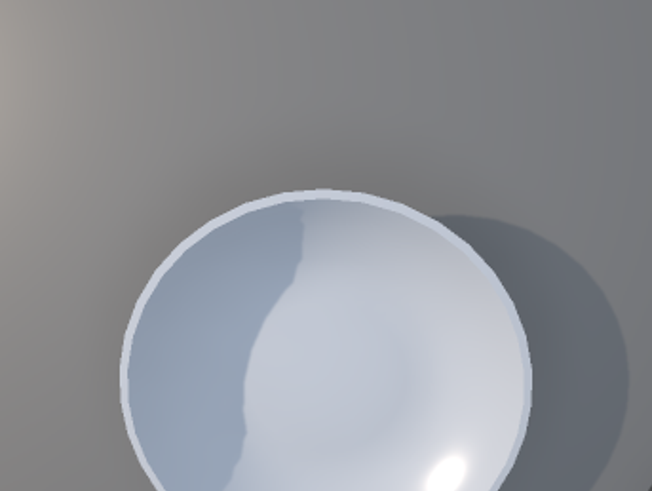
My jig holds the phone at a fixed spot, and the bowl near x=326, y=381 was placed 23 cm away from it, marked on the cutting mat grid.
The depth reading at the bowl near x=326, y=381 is 23 cm.
